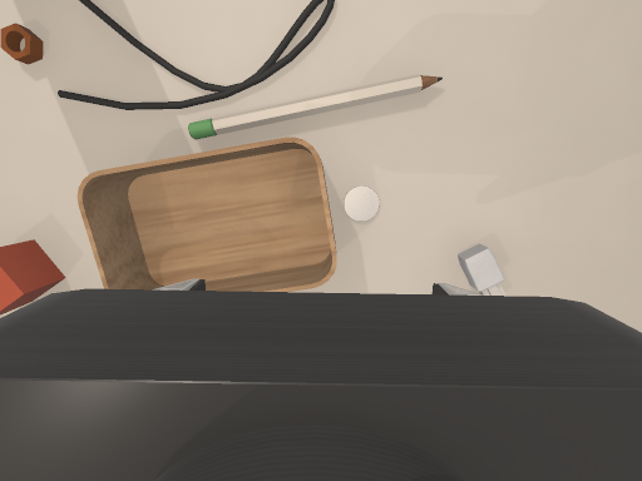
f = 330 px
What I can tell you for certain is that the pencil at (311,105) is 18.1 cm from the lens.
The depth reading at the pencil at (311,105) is 18.1 cm.
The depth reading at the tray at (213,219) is 20 cm.
